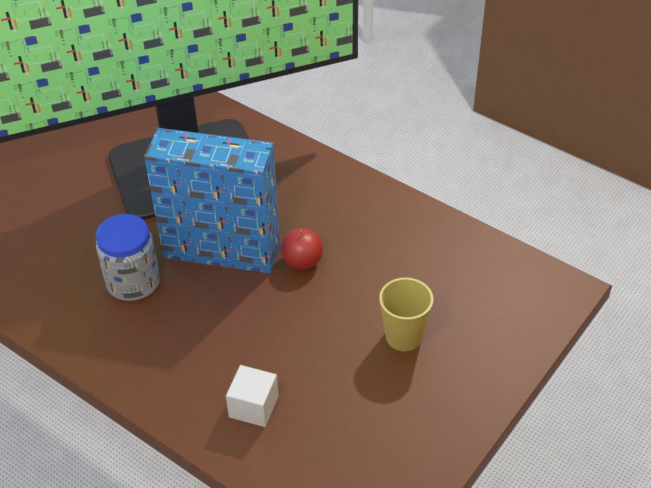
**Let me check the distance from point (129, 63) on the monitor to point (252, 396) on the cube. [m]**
0.51

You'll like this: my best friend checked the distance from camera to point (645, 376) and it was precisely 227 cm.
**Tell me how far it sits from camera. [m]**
2.27

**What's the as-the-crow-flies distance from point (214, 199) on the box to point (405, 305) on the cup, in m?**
0.29

